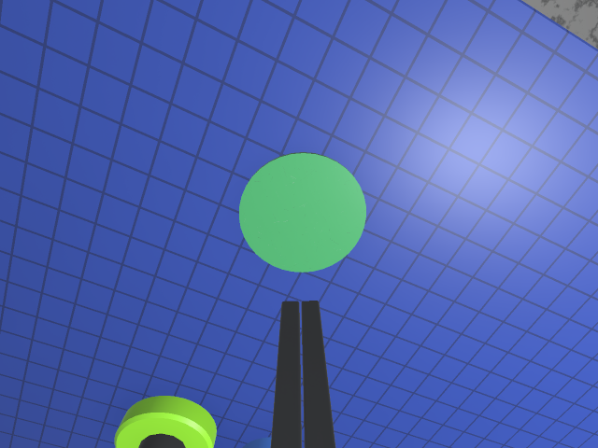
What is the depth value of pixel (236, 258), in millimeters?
251 mm
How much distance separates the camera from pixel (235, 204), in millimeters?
235 mm
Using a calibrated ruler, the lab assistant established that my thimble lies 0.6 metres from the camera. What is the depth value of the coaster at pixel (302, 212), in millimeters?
234 mm
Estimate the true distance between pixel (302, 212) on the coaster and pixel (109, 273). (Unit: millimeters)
158 mm
